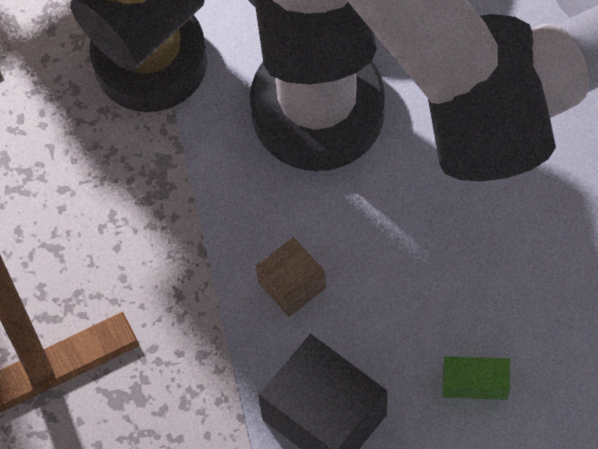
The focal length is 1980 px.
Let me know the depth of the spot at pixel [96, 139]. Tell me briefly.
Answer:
1.66 meters from the camera.
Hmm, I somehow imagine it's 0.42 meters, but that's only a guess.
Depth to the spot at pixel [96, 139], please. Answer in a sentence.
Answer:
I'd say 1.66 meters.
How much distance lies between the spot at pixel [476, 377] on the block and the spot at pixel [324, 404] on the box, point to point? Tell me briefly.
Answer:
Somewhere around 0.13 meters.
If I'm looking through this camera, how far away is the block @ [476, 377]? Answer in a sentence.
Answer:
The block @ [476, 377] sits about 1.54 meters away.
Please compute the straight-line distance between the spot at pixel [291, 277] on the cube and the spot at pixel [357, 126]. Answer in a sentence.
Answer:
That's roughly 0.14 meters.
